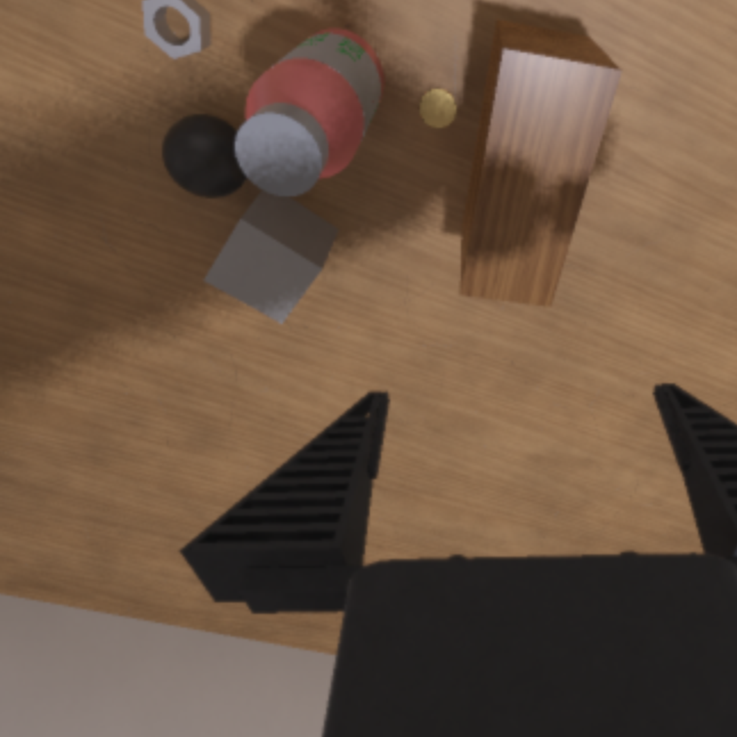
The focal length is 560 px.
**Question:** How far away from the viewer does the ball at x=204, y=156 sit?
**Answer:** 29.1 centimeters.

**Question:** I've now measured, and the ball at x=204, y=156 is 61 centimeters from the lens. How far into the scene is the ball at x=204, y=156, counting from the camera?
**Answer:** 61 centimeters.

